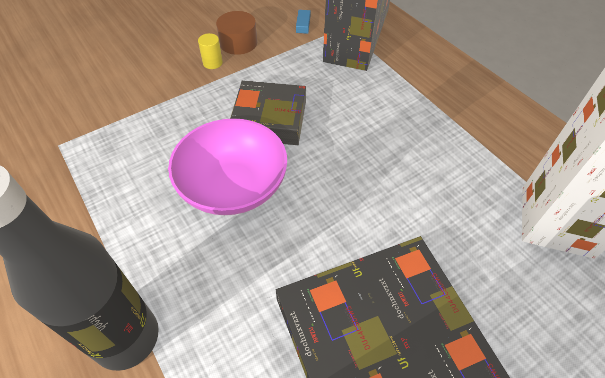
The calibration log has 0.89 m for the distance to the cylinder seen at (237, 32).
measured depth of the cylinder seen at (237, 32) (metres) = 0.89
